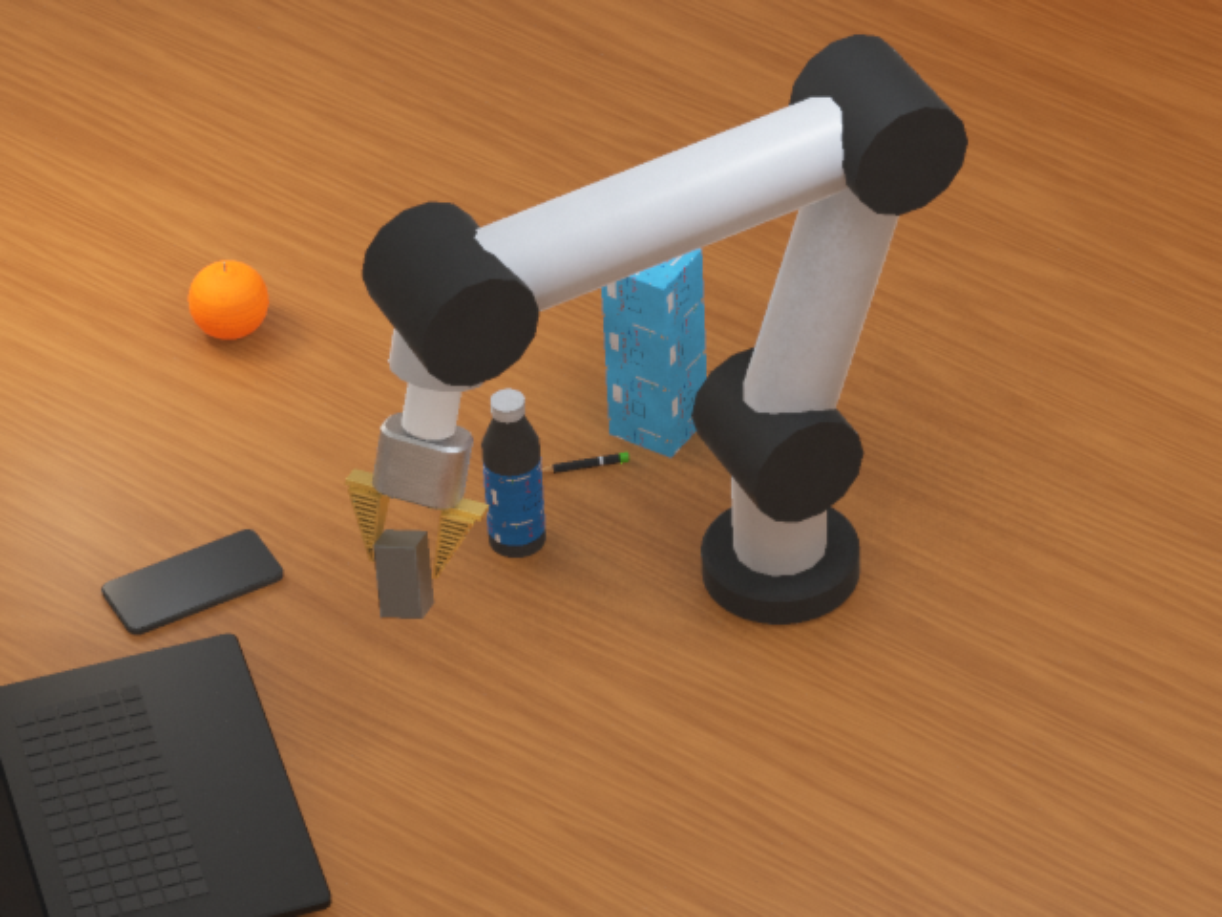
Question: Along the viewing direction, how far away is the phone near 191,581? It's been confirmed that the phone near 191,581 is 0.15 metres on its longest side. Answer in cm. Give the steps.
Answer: Real size ≈ 15.0 cm, as given
Endpoints: (115, 611), (270, 552)
Size in pixels = √((270 - 115)² + (611 - 552)²) = 166 px
Focal length ≈ 5310 px
Distance from the camera = focal length × real size / size in pixels = 5310 × 15.0 / 166 = 479.8 cm
